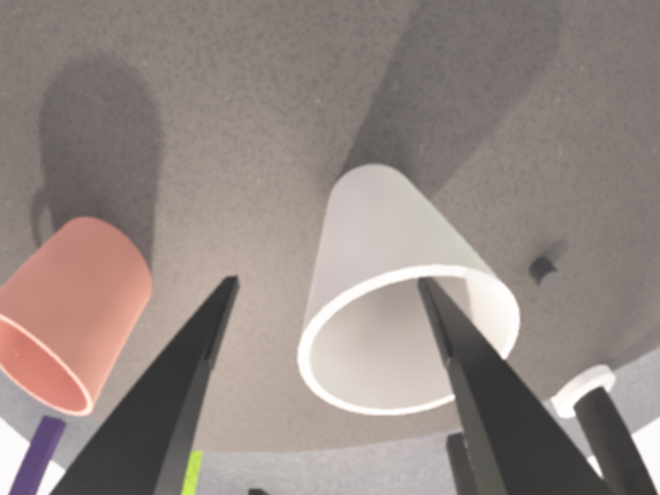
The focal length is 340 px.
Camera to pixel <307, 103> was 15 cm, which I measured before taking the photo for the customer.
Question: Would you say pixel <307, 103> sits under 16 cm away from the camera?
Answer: Yes.

